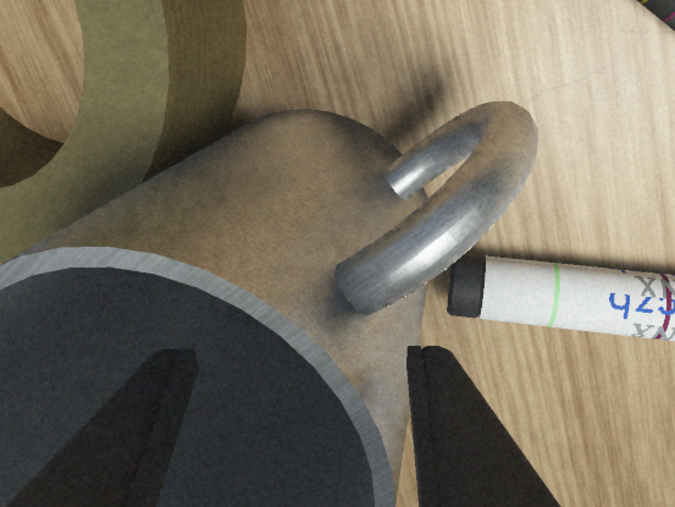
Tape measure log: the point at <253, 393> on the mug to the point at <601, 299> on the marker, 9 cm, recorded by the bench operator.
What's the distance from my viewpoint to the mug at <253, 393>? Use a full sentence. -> Measured from the camera, the mug at <253, 393> is 15.2 cm away.
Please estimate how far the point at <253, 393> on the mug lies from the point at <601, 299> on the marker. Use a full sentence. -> The Euclidean distance from the point at <253, 393> on the mug to the point at <601, 299> on the marker measures 9 cm.
